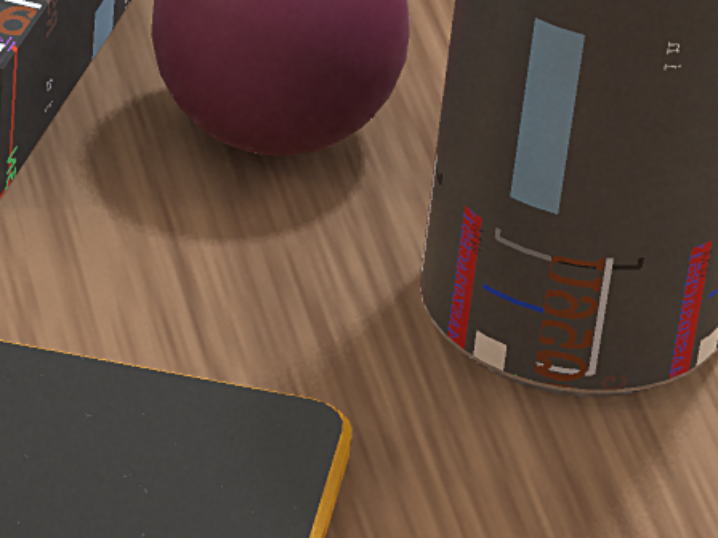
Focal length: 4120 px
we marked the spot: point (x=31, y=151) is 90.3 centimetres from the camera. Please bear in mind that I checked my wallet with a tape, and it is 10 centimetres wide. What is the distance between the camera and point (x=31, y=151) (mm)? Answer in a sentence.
No need to estimate: it's 903 mm.

